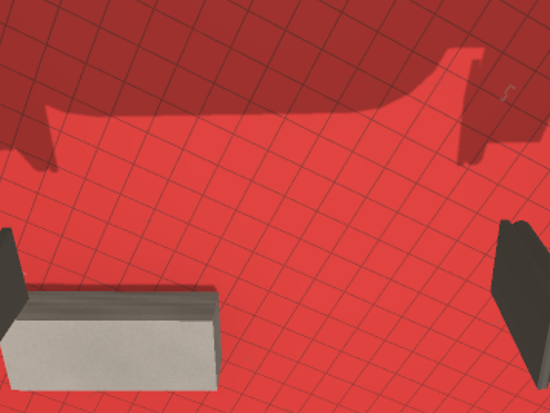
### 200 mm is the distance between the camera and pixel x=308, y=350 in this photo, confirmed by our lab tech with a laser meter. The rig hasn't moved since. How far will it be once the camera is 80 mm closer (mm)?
120

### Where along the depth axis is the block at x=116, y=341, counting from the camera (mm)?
182

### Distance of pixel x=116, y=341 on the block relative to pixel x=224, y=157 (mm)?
62

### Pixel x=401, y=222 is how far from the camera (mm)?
178

